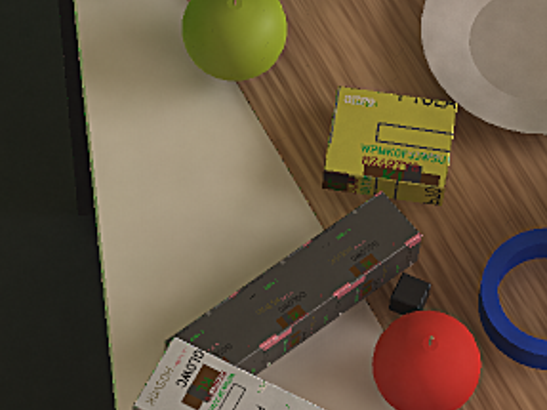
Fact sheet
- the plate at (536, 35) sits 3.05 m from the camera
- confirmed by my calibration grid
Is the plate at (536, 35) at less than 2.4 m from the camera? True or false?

false

